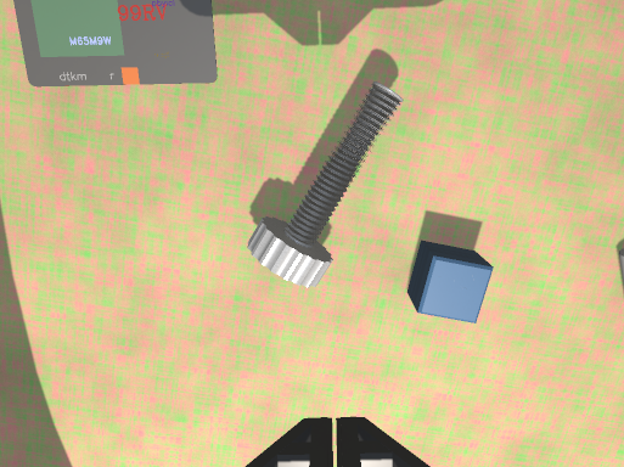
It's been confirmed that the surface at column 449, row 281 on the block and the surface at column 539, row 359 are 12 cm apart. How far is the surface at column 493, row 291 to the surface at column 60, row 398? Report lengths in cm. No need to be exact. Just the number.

33

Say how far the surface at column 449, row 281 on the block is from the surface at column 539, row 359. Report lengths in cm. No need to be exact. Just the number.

12

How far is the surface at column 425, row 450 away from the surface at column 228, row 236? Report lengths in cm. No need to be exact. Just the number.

23

